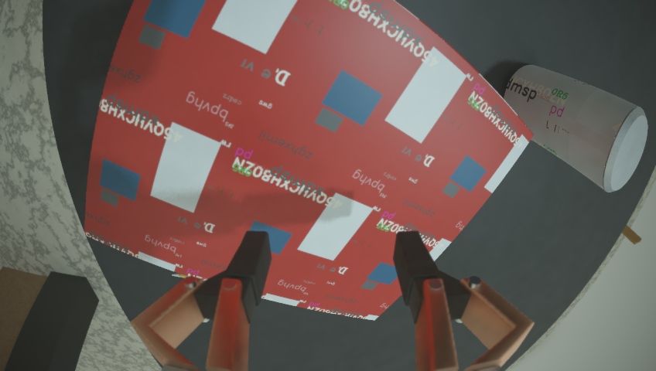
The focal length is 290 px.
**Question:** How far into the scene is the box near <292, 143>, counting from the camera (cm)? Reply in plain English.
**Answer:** Approximately 13.4 cm.

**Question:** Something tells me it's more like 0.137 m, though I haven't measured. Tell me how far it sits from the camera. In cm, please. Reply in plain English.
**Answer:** The box near <292, 143> sits about 13.4 cm away.

